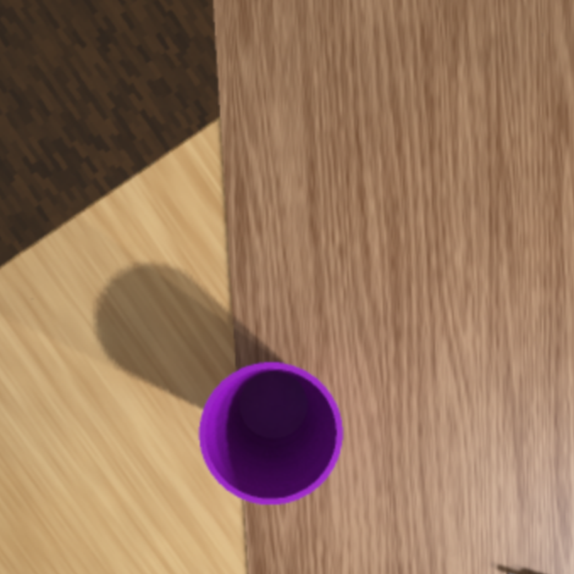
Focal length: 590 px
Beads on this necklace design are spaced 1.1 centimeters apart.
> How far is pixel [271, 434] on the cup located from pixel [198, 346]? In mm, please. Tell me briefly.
roughly 72 millimeters
